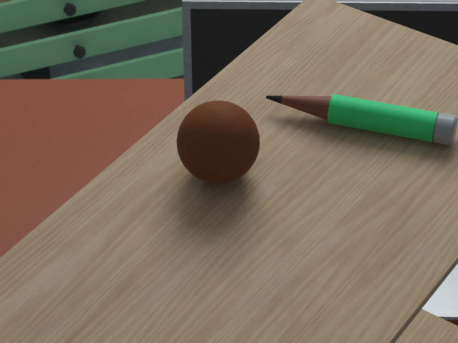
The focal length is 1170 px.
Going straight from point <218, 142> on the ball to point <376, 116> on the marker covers 0.096 m.
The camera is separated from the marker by 0.626 m.
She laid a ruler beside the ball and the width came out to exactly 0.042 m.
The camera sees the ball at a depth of 0.582 m.
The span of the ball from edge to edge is 0.042 m.
